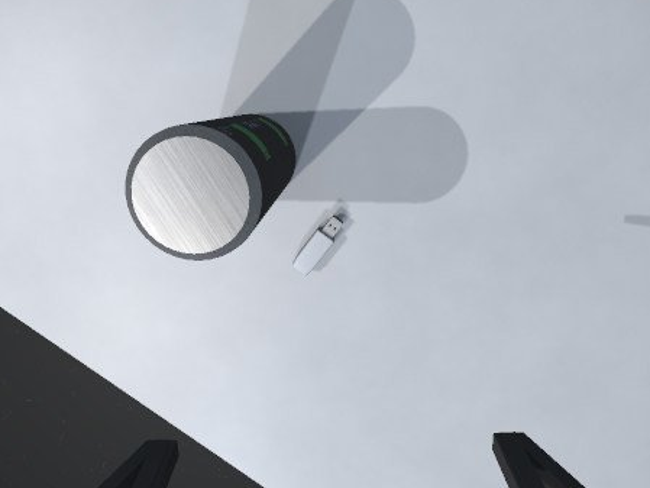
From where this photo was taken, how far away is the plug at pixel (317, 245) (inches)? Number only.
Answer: 13.1
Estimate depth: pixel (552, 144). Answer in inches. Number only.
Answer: 12.7
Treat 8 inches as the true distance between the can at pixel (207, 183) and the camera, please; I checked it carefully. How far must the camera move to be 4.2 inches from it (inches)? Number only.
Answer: 3.8
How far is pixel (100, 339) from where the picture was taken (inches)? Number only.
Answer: 14.7
